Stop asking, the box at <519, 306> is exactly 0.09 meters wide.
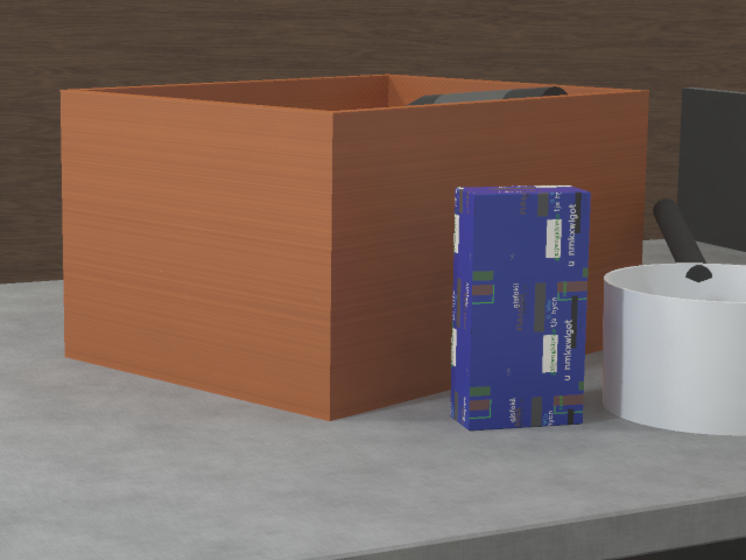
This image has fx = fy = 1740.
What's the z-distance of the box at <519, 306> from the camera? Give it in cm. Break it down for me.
Physical span ≈ 9.0 cm (as stated)
Opposite edges: (452, 306), (585, 309)
Span in the image = sqrt((585 - 452)^2 + (309 - 306)^2) = 133 px
Distance from the camera = focal length * physical span / span in the image = 1740 * 9.0 / 133 = 117.7 cm
